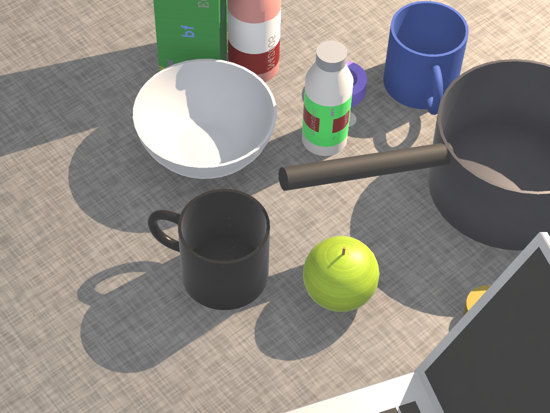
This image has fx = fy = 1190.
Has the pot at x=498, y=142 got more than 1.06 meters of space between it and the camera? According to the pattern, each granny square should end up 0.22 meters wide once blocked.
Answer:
yes
